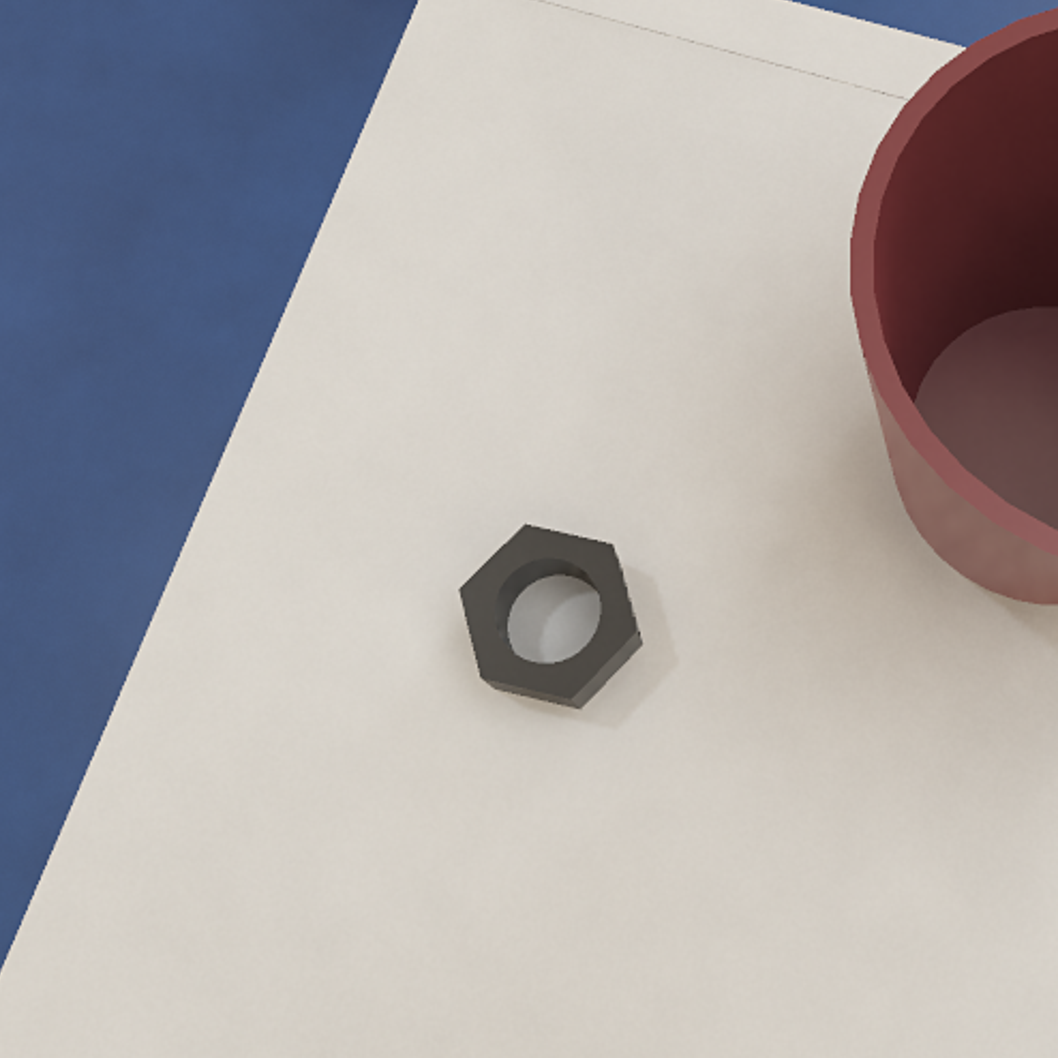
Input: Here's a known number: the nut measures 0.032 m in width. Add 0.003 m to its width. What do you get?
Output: 0.035 m
